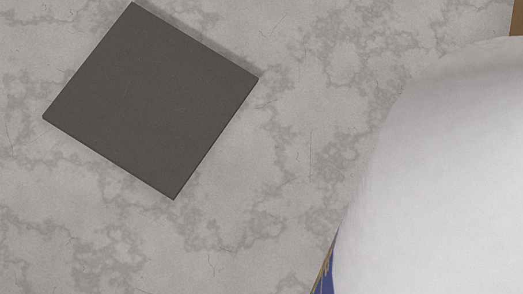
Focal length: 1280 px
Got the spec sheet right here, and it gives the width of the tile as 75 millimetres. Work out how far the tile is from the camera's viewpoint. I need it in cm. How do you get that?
Real span ≈ 7.5 cm (your figure)
Edges: (87, 58), (216, 139)
Span in the image = √((216 - 87)² + (139 - 58)²) = 152 px
Distance = focal length · real span / span in the image = 1280 · 7.5 / 152 = 63.2 cm
